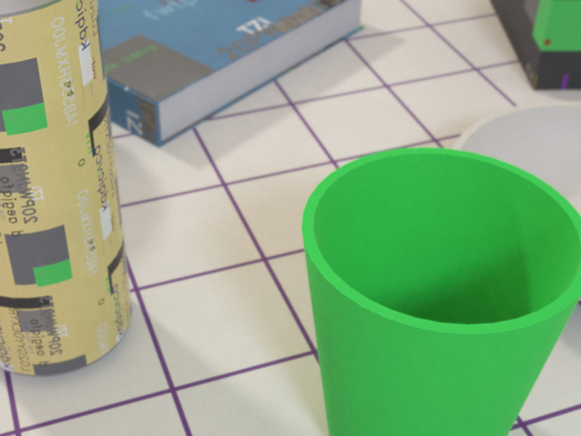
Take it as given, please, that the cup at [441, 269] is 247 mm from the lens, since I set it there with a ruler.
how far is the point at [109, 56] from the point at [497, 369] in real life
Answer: Approx. 231 mm
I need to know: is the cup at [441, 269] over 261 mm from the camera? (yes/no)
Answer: No
